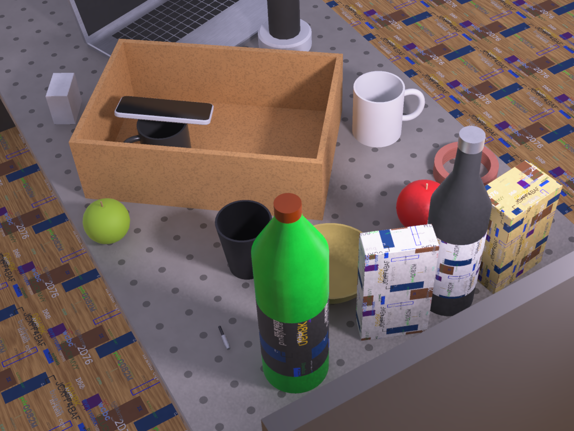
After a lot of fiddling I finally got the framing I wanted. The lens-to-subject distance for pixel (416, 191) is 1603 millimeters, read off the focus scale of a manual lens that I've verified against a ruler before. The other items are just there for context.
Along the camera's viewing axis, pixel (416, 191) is 1603 millimeters out.
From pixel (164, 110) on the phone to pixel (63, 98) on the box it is 273 millimeters.
